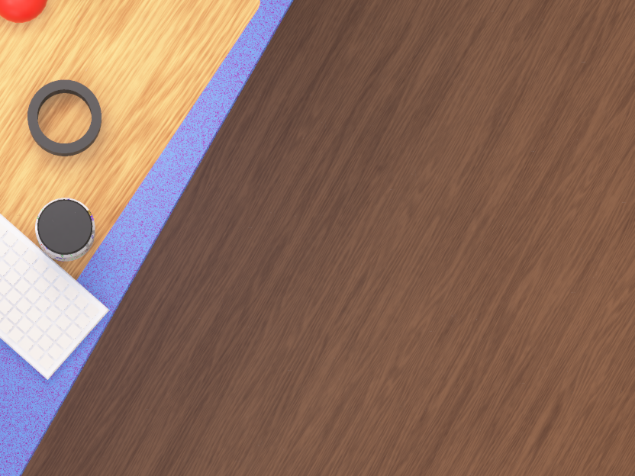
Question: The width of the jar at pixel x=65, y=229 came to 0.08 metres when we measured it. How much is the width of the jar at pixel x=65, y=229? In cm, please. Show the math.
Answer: Physical size ≈ 8.0 cm (as stated)
So the width is 8.0 cm.
